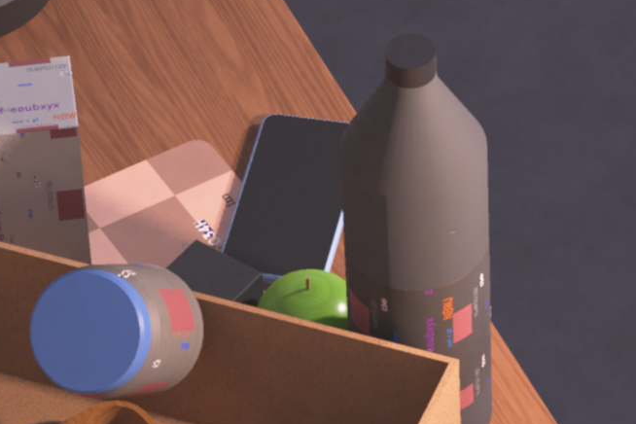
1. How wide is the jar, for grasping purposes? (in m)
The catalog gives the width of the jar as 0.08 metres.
0.08 metres
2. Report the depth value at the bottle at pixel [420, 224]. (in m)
3.18 metres
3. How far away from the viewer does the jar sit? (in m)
3.19 metres
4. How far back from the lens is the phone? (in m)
3.49 metres
